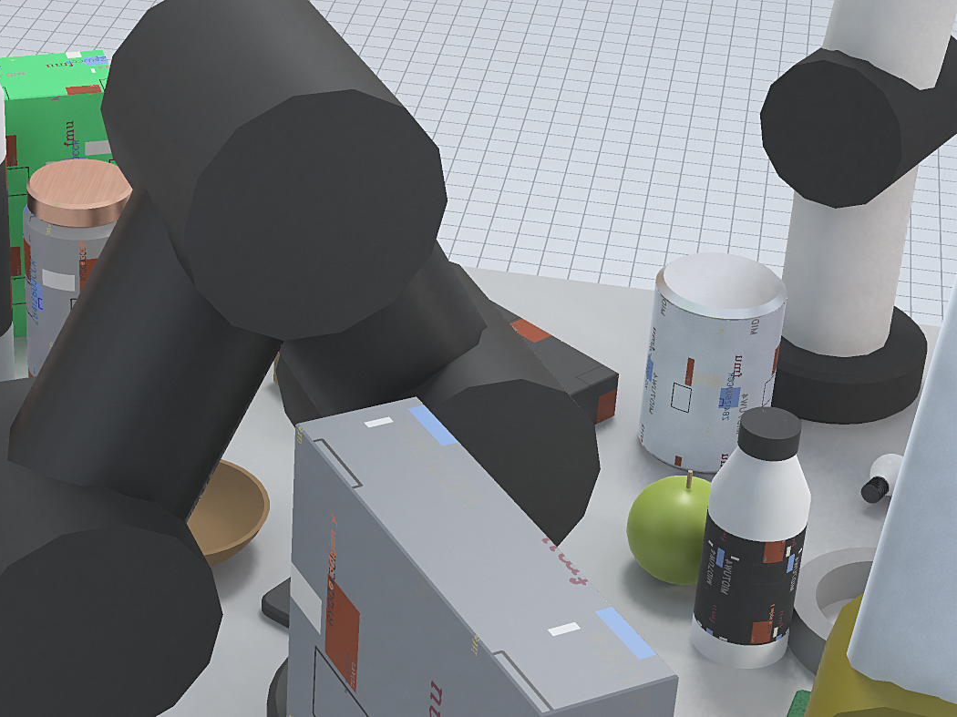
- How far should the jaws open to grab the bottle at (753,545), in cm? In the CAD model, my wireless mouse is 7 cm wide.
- 5 centimetres
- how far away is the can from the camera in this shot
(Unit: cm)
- 135 centimetres
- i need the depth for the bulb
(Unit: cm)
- 137 centimetres
